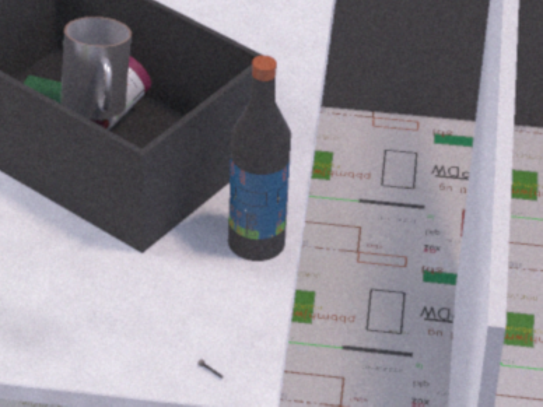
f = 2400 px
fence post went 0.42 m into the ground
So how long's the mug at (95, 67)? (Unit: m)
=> 0.14
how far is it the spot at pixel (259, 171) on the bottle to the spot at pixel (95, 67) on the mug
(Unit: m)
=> 0.28
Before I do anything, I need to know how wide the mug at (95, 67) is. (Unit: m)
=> 0.09
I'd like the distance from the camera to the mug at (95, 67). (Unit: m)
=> 3.15
